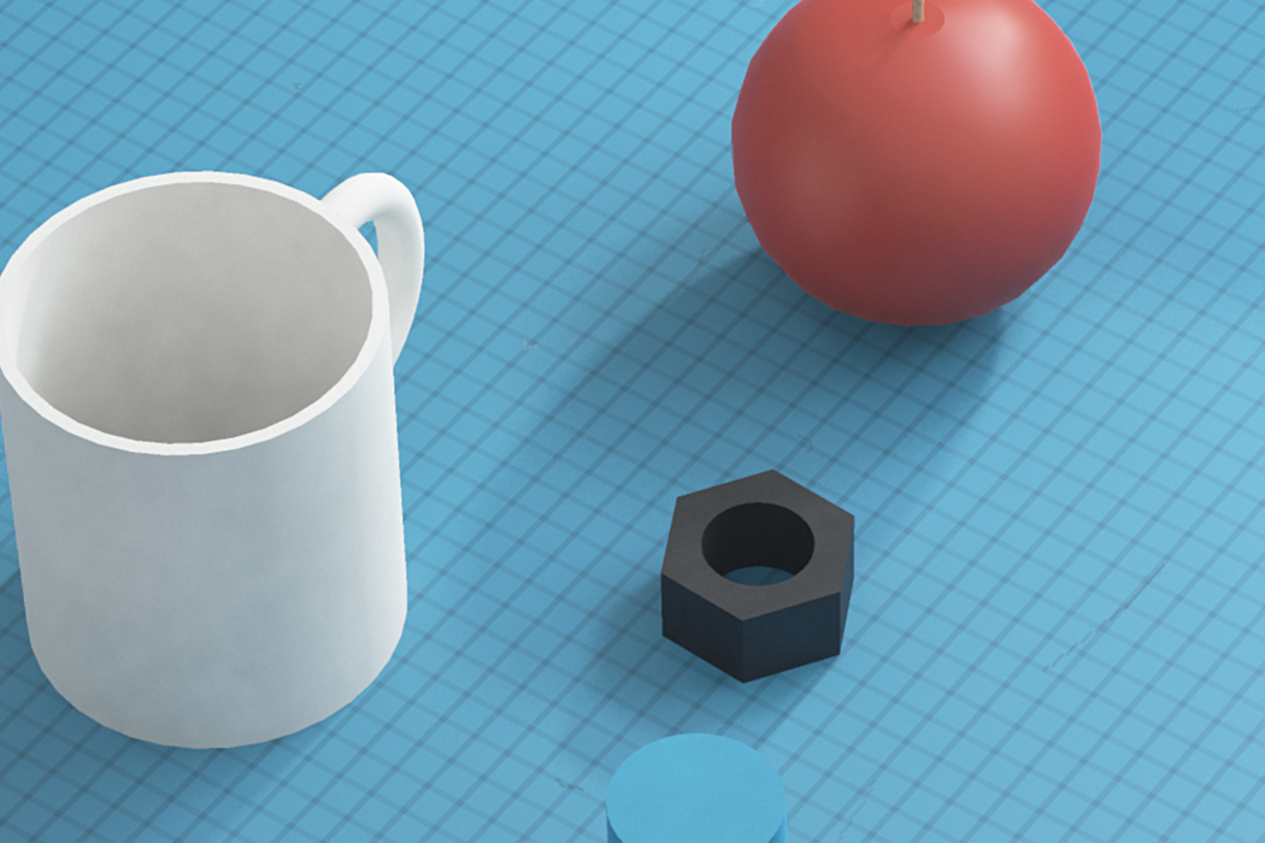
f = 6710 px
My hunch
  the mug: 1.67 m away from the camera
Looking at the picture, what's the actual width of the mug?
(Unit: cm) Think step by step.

Depth ≈ 139.6 cm
Edges: (6, 459), (398, 462)
Span in the image = √((398 − 6)² + (462 − 459)²) = 392 px
True span = depth × span in the image / focal length = 139.6 × 392 / 6710 = 8.2 cm
